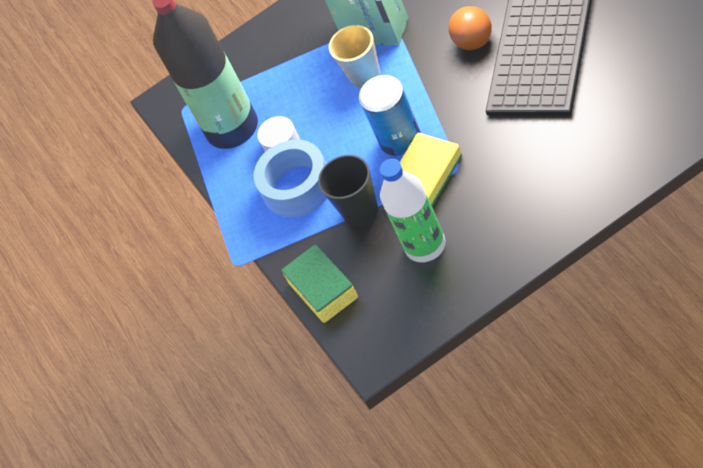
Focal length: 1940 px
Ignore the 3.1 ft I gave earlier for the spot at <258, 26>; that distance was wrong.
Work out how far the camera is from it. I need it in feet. 10.3
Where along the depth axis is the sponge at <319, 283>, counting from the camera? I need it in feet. 9.2
